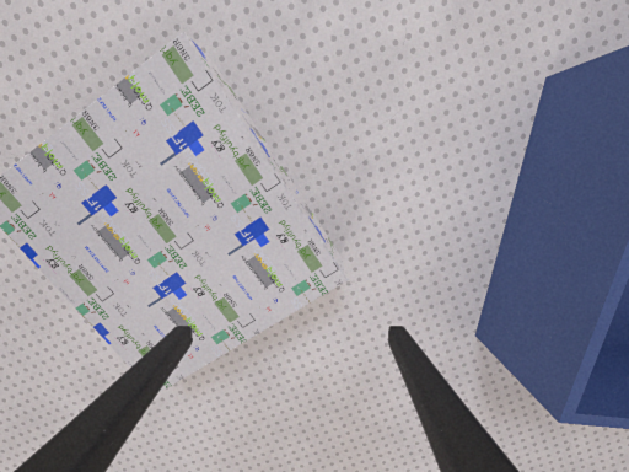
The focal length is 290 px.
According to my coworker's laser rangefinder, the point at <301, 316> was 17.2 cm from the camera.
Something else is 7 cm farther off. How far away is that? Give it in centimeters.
24.2
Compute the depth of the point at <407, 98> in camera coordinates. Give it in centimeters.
14.4
